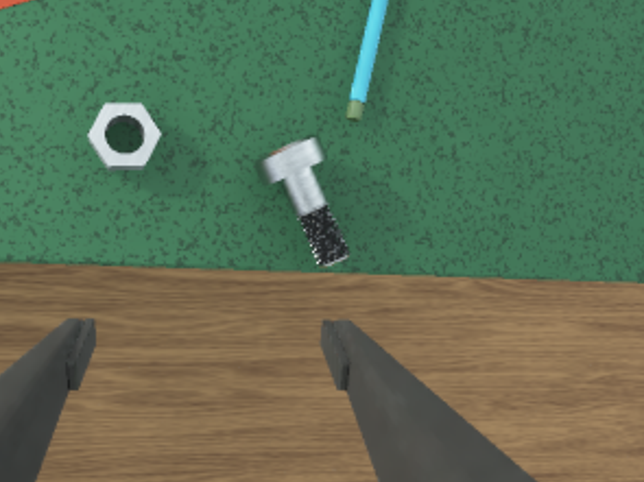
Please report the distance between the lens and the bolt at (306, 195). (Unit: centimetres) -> 28.6 cm or so.
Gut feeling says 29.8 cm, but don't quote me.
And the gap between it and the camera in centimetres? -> Maybe 28.6 cm.
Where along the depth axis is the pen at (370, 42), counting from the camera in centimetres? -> Close to 32.4 cm.
